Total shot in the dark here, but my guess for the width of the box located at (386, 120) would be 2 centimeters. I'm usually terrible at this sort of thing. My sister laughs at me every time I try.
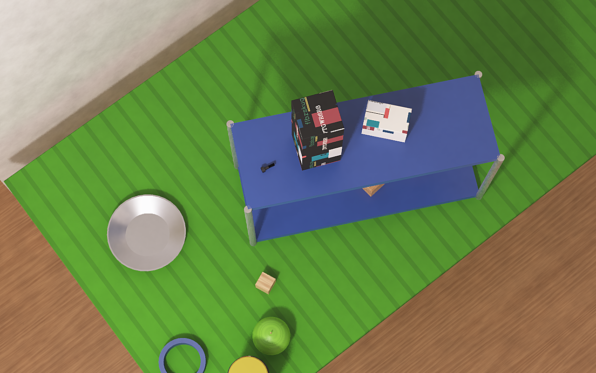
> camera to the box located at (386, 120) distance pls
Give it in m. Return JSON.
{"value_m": 2.21}
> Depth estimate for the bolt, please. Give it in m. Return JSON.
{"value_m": 2.23}
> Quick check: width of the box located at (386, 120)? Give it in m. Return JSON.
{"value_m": 0.08}
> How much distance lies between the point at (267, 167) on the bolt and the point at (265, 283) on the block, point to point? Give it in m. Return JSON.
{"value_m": 0.31}
